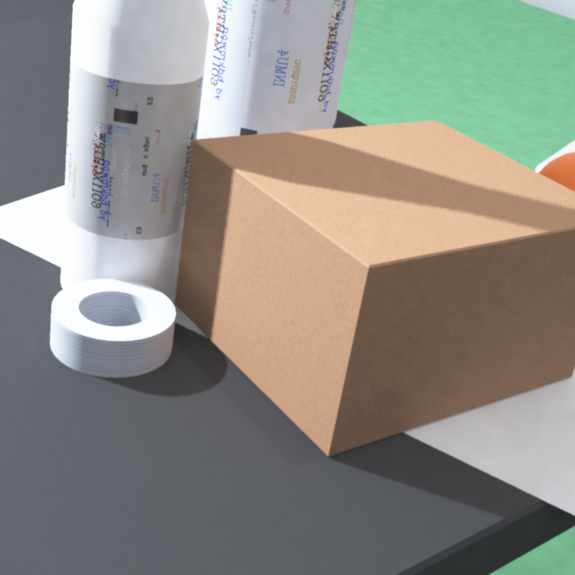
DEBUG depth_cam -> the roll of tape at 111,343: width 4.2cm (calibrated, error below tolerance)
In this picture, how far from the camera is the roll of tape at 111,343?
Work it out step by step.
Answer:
Real span = 4.2 cm, as given
Opposite edges: (50, 325), (173, 330)
Span in pixels = sqrt((173 - 50)^2 + (330 - 325)^2) = 123 px
Focal length: about 950 px
Depth = focal length * real span / span in pixels = 950 * 4.2 / 123 = 32.4 cm
